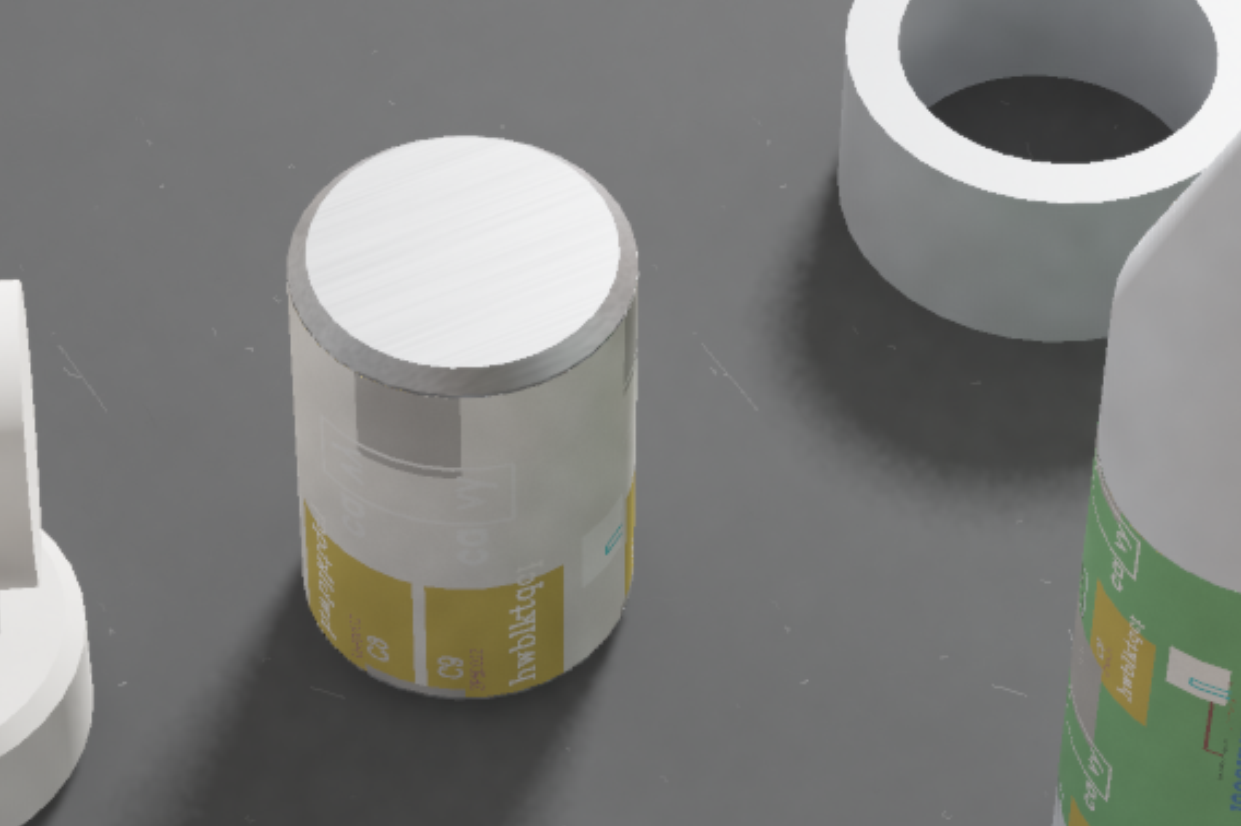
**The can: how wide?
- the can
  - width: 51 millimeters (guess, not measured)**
The can: about 72 millimeters.

